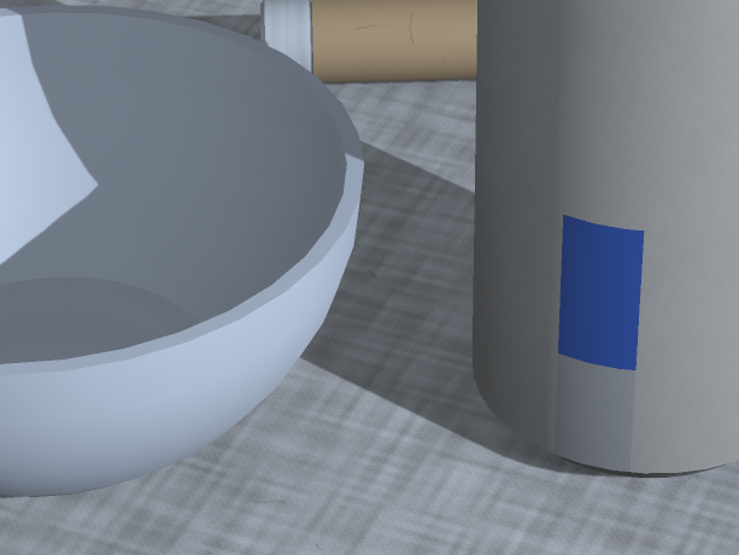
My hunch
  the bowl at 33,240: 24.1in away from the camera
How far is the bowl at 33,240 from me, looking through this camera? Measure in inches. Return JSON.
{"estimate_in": 20.7}
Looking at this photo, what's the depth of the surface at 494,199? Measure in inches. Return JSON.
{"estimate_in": 18.2}
